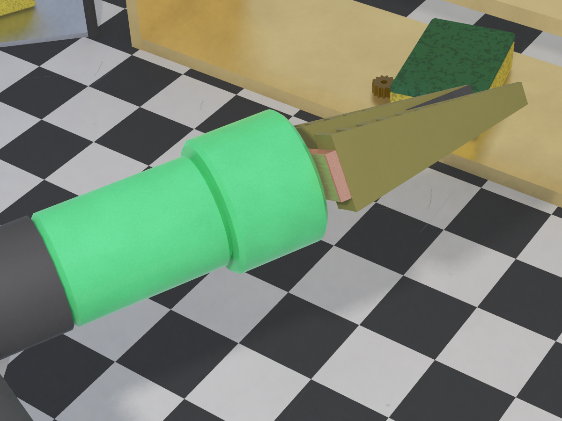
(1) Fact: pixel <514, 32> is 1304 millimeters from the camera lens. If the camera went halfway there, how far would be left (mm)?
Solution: It works out to 652 millimeters.
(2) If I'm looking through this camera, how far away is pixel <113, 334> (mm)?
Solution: The depth is 977 millimeters.
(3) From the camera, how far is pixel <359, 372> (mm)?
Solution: 937 millimeters.
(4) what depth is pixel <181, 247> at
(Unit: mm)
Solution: That's 609 millimeters.
